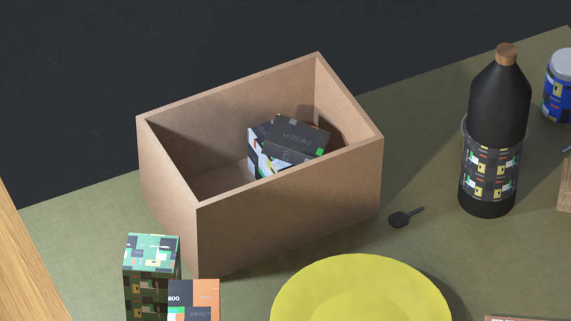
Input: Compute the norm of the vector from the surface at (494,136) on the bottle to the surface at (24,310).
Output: 0.76 meters
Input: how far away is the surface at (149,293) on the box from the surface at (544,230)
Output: 0.64 meters
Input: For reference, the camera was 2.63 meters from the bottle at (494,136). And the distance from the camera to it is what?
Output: 2.63 meters
